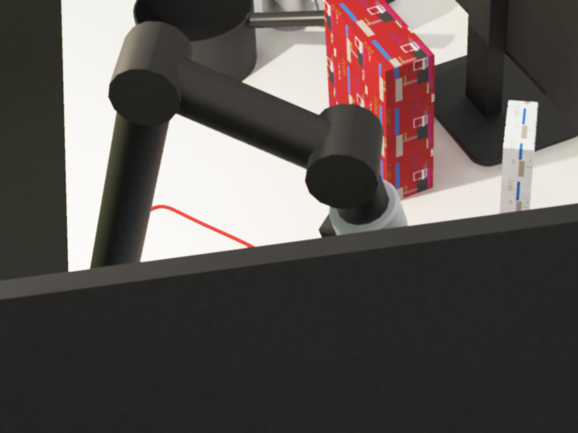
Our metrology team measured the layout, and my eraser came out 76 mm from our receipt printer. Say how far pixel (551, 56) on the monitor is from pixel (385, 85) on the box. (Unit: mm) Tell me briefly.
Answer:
The distance is about 218 mm.
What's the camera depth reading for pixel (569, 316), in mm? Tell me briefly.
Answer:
About 1165 mm.
